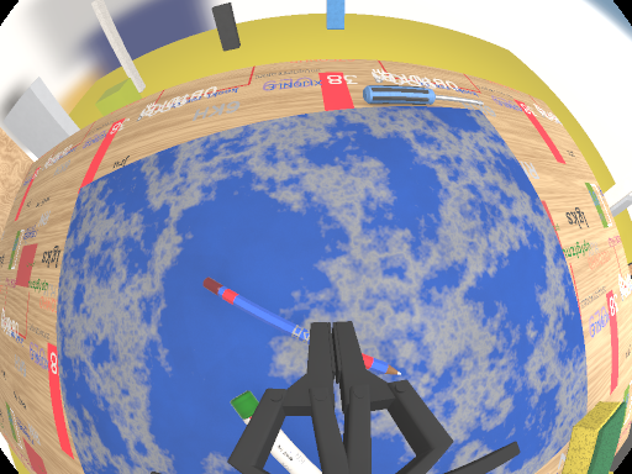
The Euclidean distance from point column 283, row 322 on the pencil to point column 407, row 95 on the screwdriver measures 22cm.
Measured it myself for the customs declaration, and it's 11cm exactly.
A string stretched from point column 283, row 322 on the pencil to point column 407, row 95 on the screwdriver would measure 11cm.
